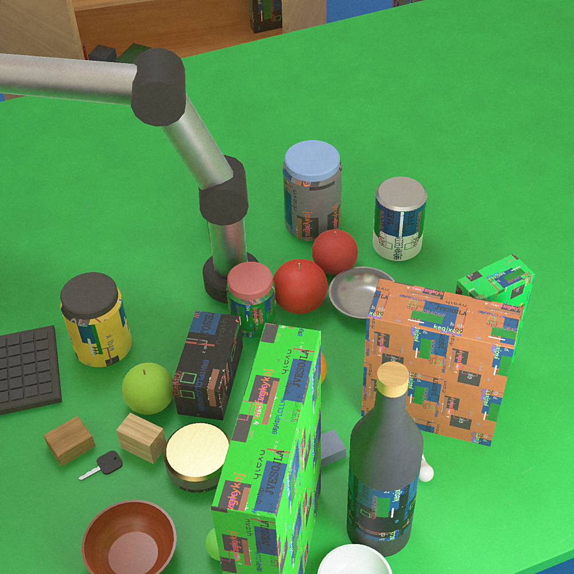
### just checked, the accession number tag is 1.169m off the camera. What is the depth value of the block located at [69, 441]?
1.159m

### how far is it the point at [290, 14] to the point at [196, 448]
1.264m

